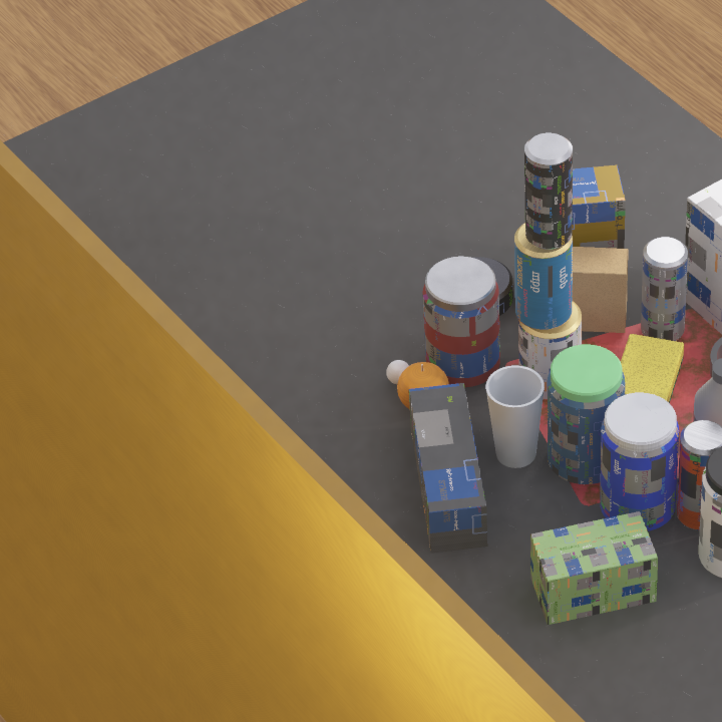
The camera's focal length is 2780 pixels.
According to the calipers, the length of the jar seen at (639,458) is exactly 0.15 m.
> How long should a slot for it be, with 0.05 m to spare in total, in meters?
0.2
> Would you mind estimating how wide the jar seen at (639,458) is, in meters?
0.1
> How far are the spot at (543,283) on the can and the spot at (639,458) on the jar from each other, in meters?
0.28
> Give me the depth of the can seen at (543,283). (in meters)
3.57
